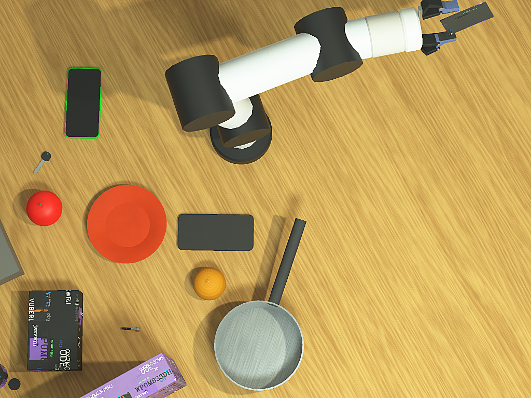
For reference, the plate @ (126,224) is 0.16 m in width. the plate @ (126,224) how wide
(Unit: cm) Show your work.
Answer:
Physical size ≈ 16.0 cm (given)
So the width is 16.0 cm.
